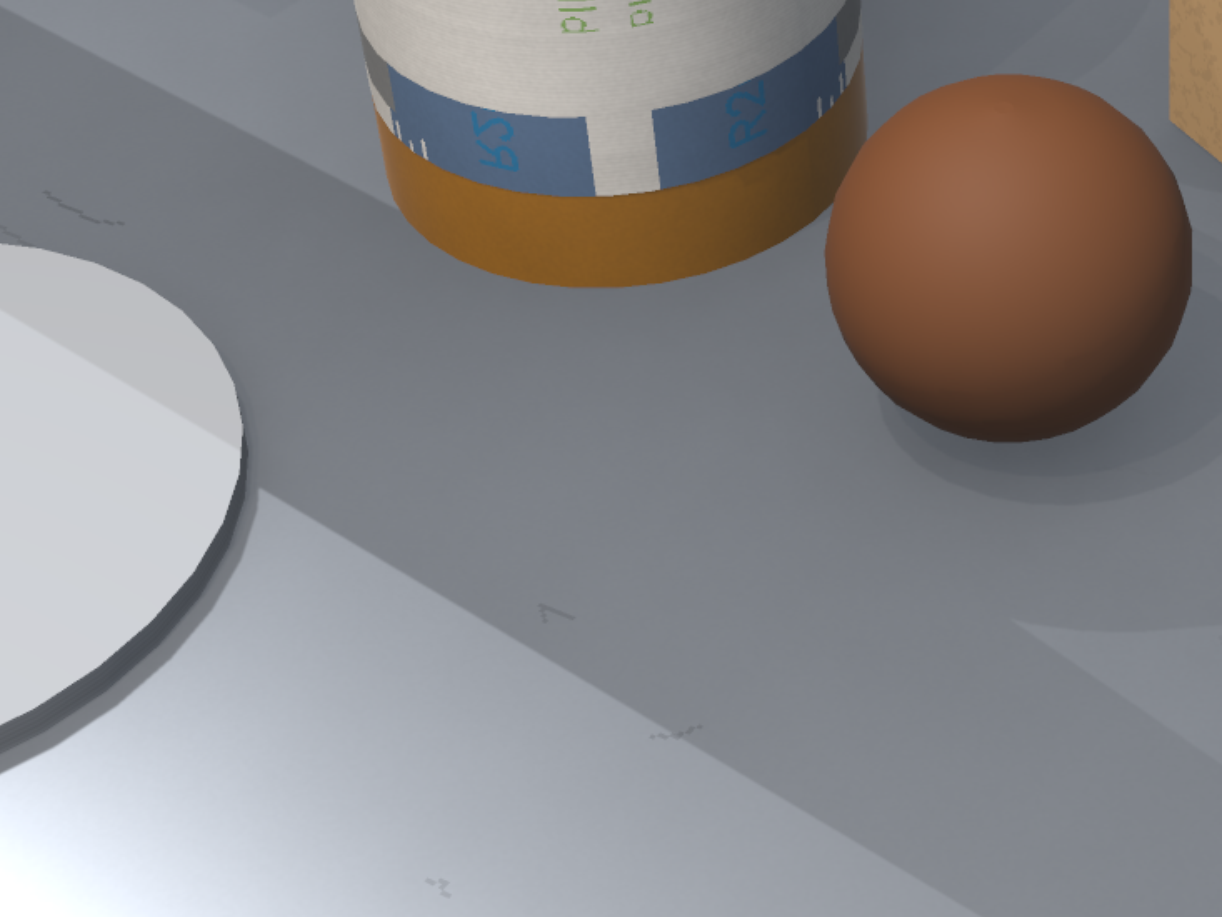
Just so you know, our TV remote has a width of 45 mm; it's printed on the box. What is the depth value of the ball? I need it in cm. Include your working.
True size: about 4.3 cm
Endpoints: (826, 258), (1191, 258)
Size in the image = 1191 - 826 = 365 px
Focal length: about 3310 px
Depth = focal length * true size / size in the image = 3310 * 4.3 / 365 = 39.0 cm
